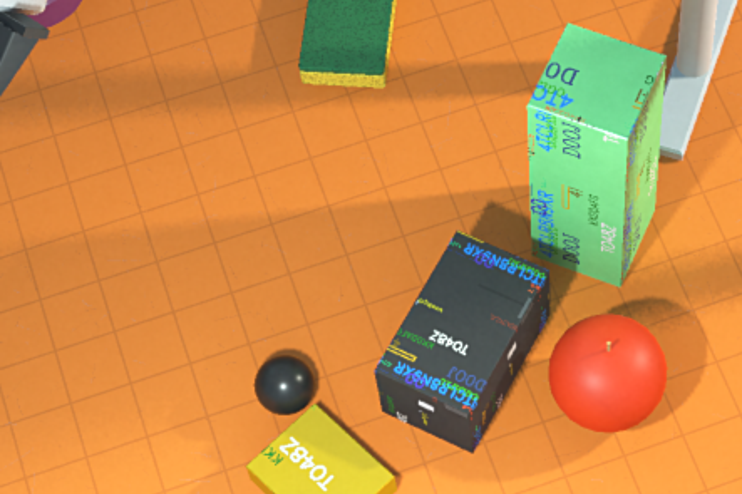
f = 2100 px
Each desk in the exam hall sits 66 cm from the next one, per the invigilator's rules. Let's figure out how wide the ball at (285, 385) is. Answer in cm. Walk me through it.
Distance from the camera: about 145.9 cm
Edge pixels: (255, 385), (314, 385)
Span in the image = 314 - 255 = 59 px
Actual span = distance from the camera * span in the image / focal length = 145.9 * 59 / 2100 = 4.1 cm
